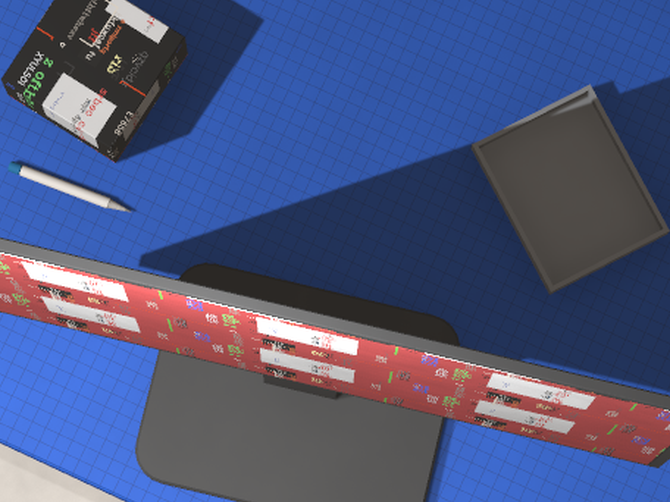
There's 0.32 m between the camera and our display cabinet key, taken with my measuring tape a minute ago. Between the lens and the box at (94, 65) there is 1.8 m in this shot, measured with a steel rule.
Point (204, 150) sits 1.8 m from the camera.
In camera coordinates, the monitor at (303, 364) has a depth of 1.6 m.
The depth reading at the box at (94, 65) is 1.8 m.
